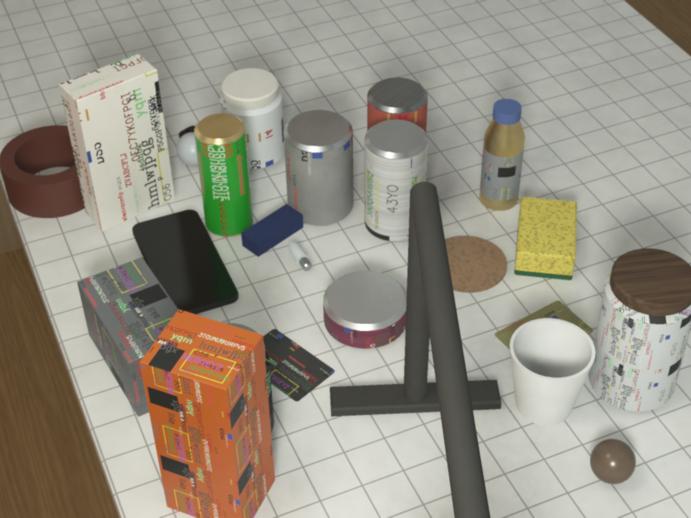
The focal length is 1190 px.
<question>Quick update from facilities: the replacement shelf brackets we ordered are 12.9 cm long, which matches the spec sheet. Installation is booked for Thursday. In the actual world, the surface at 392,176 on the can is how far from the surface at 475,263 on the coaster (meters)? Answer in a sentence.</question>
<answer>The direct distance between the surface at 392,176 on the can and the surface at 475,263 on the coaster works out to 0.131m.</answer>
